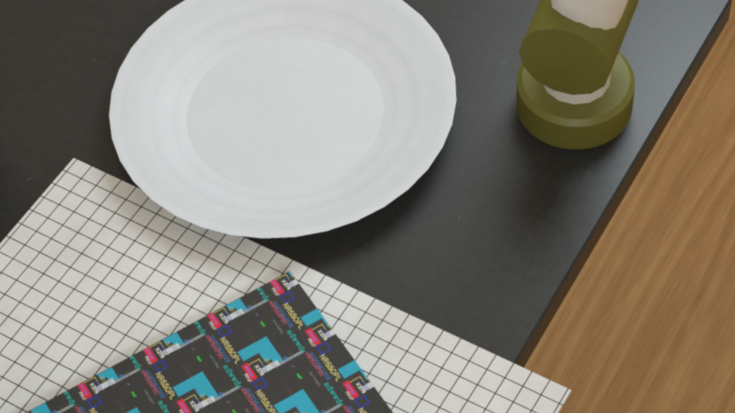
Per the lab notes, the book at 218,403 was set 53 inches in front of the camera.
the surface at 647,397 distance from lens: 85 inches
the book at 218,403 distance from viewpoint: 53 inches
